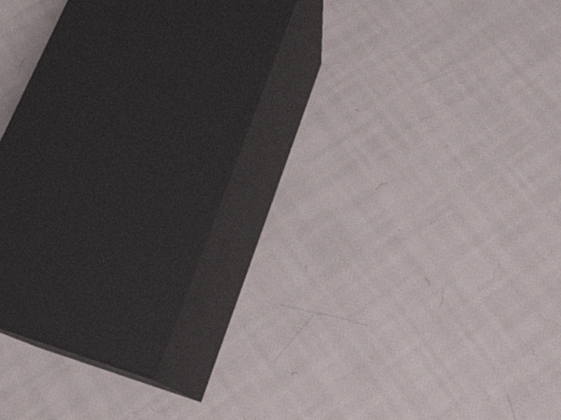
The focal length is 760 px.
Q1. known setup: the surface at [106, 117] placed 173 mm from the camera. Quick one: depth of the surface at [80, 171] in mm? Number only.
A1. 169

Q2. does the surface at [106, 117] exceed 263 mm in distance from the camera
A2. no

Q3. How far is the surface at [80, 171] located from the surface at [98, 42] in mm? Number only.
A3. 32

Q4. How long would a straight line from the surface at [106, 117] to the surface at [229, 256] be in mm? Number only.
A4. 48

